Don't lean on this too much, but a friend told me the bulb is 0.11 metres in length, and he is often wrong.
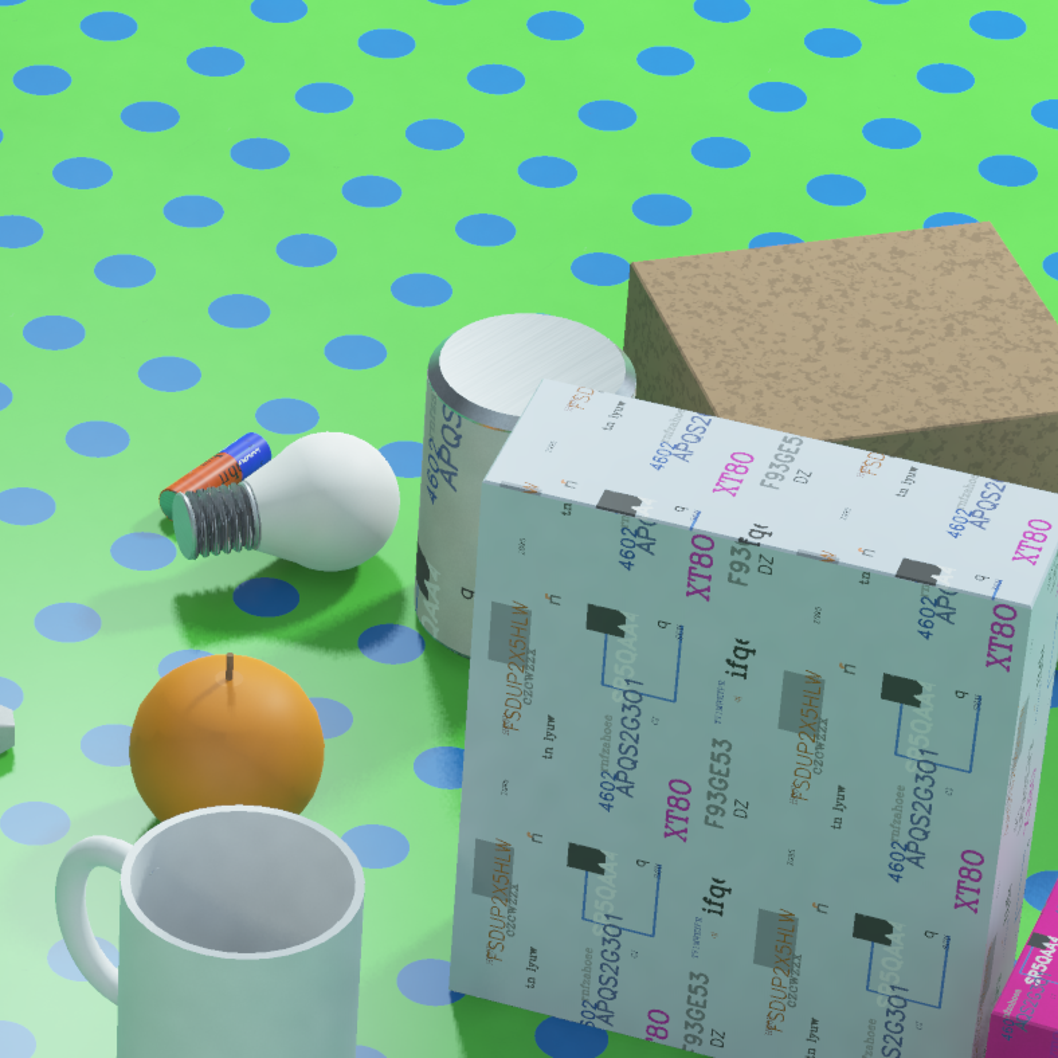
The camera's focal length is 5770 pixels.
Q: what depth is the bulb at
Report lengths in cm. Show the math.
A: True span ≈ 8.2 cm
Edges: (173, 501), (399, 501)
Span in pixels = 399 - 173 = 226 px
Distance = focal length · true span / span in pixels = 5770 · 8.2 / 226 = 209.4 cm
